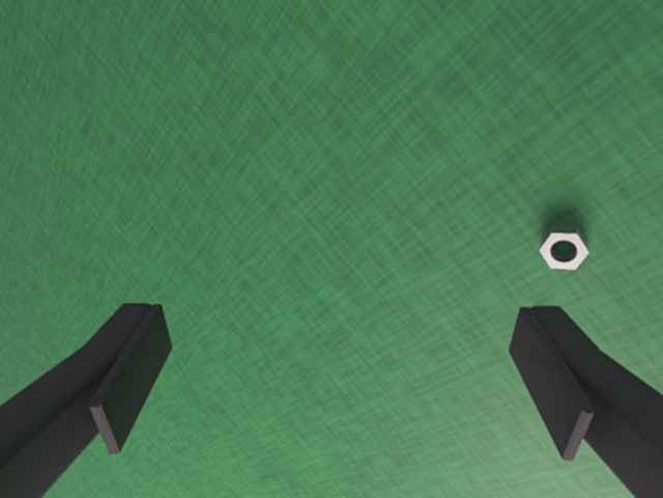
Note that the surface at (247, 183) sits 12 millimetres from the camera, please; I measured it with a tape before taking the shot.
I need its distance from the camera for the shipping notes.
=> It looks closer to 211 millimetres, so I'd double-check that 12 millimetres.
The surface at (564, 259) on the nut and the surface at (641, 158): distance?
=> About 39 millimetres
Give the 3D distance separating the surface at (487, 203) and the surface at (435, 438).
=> About 123 millimetres
